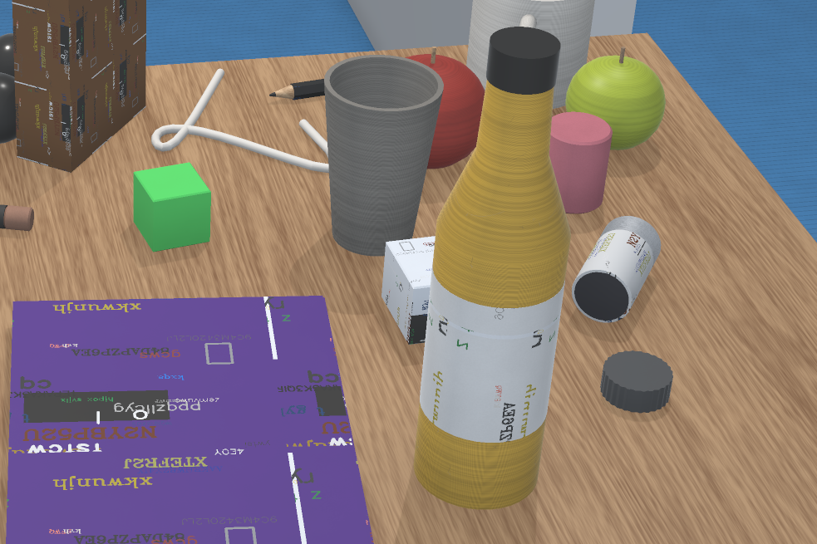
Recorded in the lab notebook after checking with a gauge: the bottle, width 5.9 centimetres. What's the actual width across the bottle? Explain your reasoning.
Actual span ≈ 5.9 cm, as given
Answer: 5.9 cm
